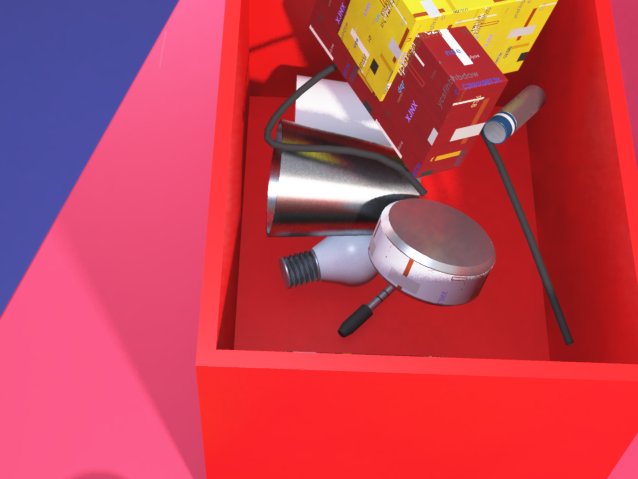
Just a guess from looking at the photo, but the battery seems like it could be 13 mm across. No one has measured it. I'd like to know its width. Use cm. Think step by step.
Depth ≈ 83.0 cm
Opposite edges: (506, 105), (523, 123)
Span in pixels = √((523 − 506)² + (123 − 105)²) = 25 px
Focal length ≈ 1180 px
Physical span = depth × span in pixels / focal length = 83.0 × 25 / 1180 = 1.8 cm
